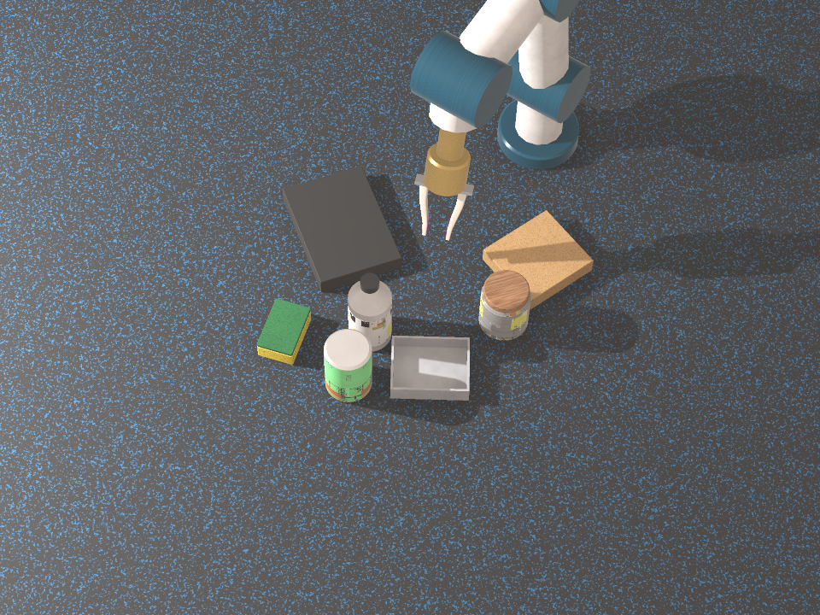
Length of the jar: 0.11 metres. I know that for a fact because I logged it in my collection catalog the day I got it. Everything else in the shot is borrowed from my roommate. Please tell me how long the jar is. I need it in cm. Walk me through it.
Physical size = 11.0 cm (your figure)
So the length is 11.0 cm.
